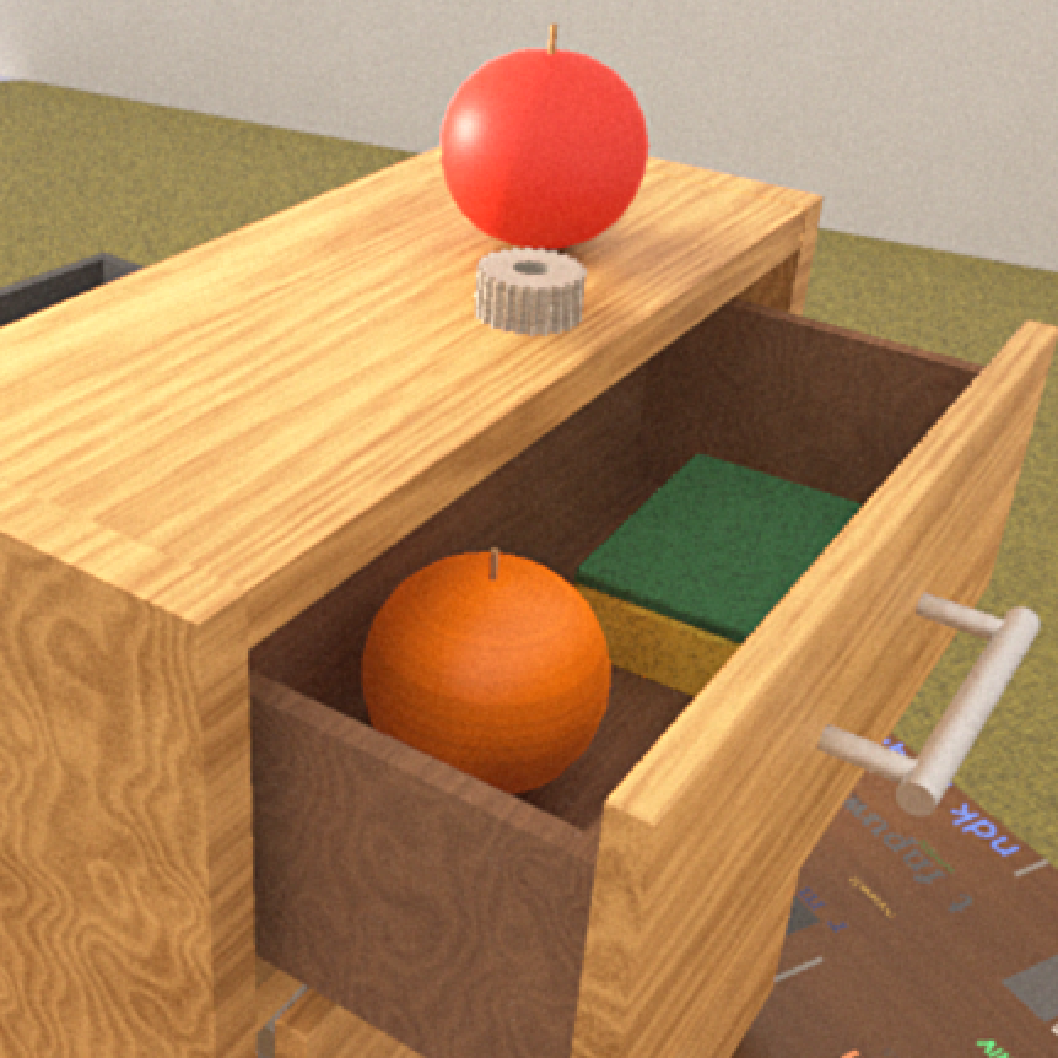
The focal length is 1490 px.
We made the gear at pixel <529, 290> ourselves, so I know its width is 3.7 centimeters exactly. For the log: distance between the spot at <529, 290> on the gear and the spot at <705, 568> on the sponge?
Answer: 14.7 centimeters.
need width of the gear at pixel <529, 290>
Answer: 3.7 centimeters.
